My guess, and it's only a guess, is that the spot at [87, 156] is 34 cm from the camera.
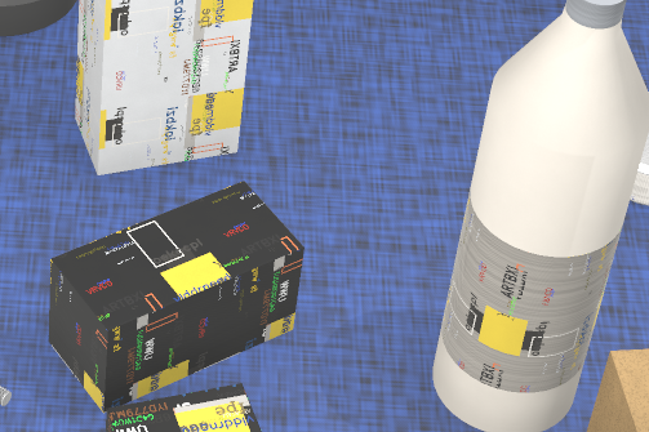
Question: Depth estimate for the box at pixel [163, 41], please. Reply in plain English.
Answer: The box at pixel [163, 41] has a depth from the camera of 140 cm.

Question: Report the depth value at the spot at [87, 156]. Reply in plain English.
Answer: Measured from the camera, the spot at [87, 156] is 148 cm away.

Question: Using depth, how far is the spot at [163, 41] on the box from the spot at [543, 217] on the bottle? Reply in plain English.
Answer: A string stretched from the spot at [163, 41] on the box to the spot at [543, 217] on the bottle would measure 31 cm.

